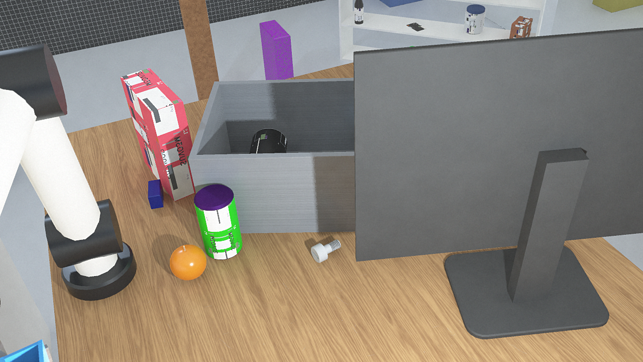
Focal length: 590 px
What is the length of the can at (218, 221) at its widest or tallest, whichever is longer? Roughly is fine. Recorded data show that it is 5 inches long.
5 inches

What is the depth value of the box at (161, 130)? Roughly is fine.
approximately 40 inches

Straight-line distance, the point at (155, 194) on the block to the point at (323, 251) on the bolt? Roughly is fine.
approximately 14 inches

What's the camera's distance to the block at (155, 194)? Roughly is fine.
approximately 43 inches

